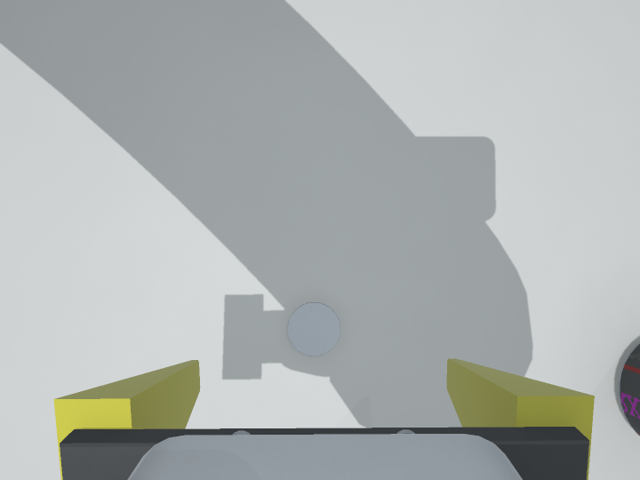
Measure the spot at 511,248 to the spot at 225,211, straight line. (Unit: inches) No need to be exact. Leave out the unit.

5

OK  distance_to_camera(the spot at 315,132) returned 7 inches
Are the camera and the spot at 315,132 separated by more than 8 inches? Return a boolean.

false

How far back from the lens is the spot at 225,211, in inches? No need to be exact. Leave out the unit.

7

